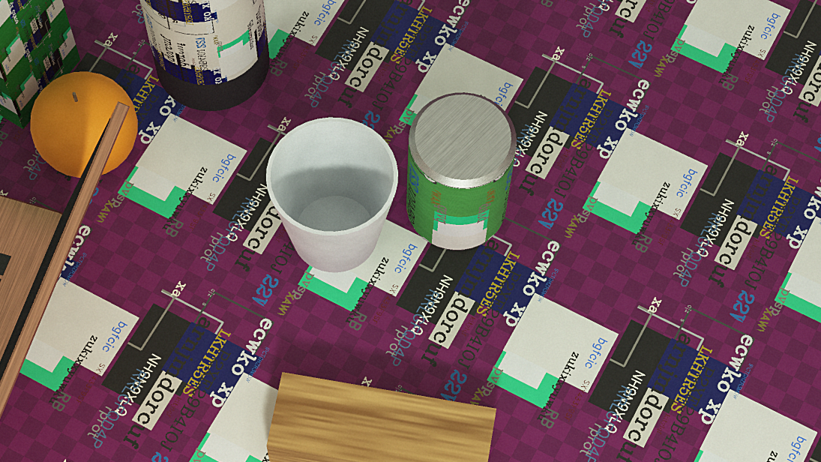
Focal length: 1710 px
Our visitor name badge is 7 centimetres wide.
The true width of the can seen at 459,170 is 7 centimetres.
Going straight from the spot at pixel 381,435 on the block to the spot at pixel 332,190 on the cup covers 20 centimetres.
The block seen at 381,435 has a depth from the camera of 117 centimetres.
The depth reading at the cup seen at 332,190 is 126 centimetres.
